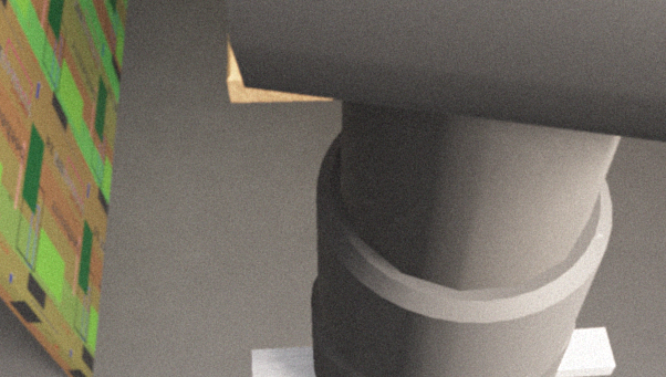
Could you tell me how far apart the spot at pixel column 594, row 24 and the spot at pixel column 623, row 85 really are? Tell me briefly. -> Straight line: 1.1 cm.
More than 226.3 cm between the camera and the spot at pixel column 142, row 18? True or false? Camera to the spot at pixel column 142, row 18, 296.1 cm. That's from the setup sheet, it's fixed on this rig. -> True
